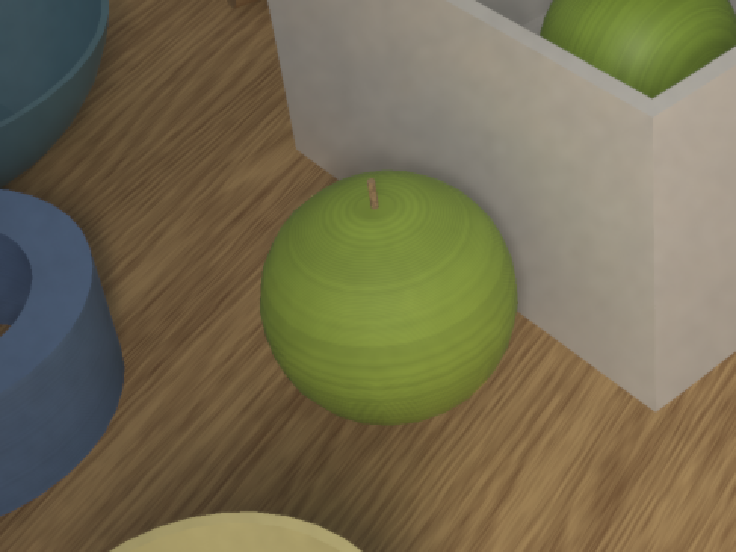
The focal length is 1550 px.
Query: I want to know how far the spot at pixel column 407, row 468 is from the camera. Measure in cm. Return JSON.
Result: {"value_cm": 49.9}
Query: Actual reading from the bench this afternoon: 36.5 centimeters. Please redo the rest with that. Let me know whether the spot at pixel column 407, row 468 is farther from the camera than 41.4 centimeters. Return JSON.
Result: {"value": false}
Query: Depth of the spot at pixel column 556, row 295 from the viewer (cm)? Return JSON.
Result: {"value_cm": 37.7}
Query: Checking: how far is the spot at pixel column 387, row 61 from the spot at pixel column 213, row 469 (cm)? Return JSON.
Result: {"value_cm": 10.8}
